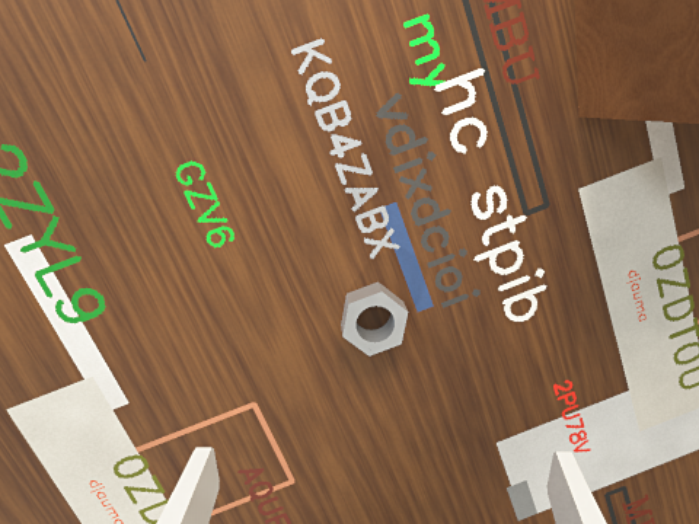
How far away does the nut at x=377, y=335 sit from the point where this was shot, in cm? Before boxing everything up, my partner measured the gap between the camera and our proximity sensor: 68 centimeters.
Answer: 18 centimeters
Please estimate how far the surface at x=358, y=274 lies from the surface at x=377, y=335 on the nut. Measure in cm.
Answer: 2 centimeters
